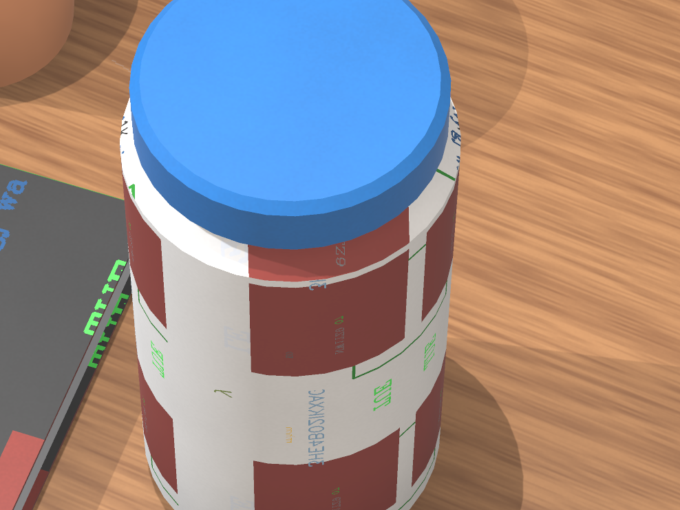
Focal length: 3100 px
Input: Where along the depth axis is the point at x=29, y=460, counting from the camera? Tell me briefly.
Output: Measured from the camera, the point at x=29, y=460 is 0.681 meters away.
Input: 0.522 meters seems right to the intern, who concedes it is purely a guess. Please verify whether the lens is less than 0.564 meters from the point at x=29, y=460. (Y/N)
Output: N
